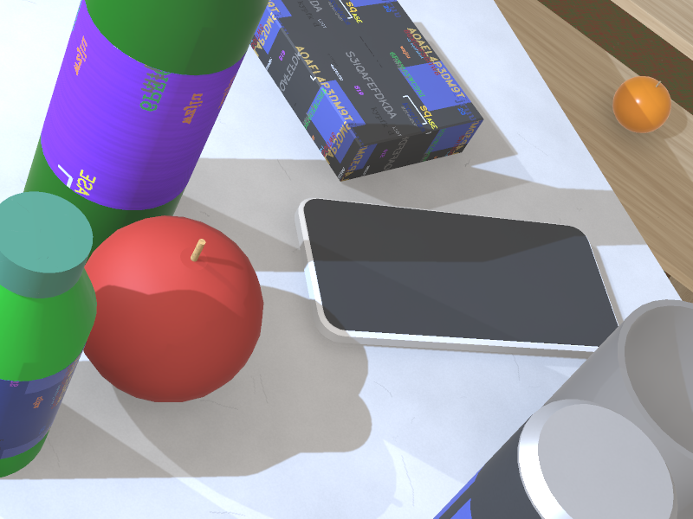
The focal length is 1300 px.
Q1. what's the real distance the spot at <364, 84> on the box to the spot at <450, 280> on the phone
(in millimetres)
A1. Around 104 millimeters.

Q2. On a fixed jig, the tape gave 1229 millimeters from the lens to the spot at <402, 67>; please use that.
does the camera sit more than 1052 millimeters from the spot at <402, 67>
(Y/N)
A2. Y

